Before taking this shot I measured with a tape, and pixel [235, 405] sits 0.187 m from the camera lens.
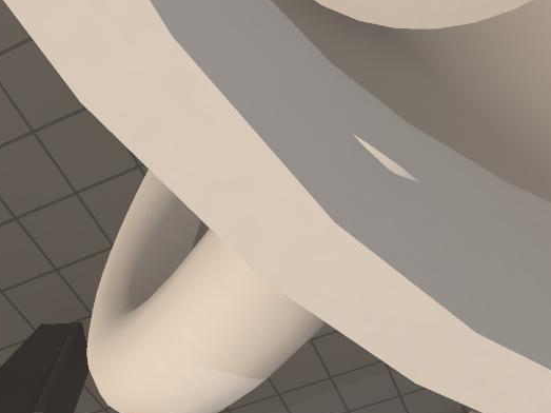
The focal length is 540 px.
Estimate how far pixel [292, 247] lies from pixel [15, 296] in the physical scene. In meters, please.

0.16

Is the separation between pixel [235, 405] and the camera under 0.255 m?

yes

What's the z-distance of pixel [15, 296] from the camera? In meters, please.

0.158

